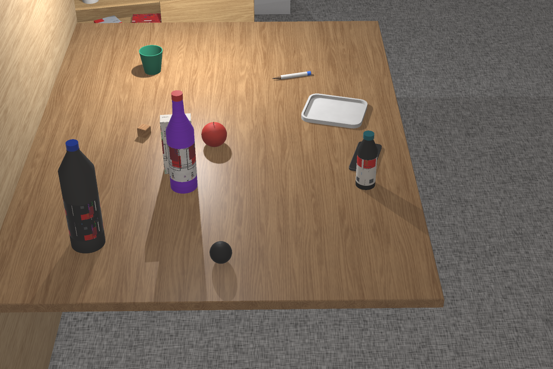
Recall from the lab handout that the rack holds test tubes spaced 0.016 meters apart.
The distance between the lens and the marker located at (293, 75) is 3 meters.
